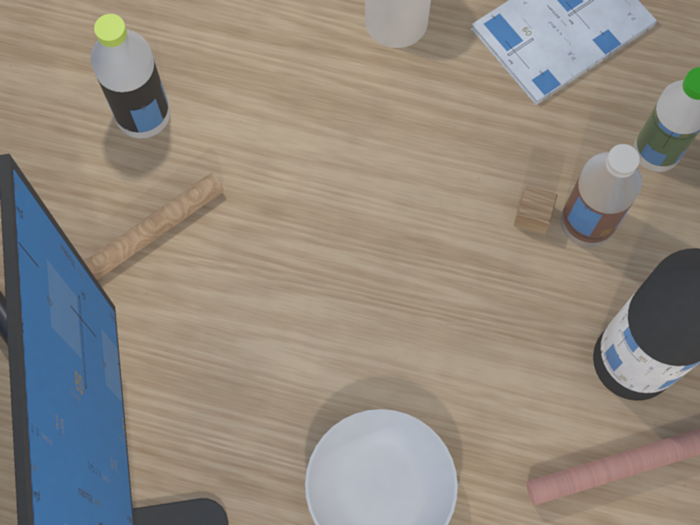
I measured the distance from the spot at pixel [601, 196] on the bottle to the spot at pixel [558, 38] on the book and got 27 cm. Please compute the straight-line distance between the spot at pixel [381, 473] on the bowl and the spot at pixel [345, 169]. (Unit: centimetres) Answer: 34cm
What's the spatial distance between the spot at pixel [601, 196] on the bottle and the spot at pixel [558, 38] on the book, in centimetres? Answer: 27cm
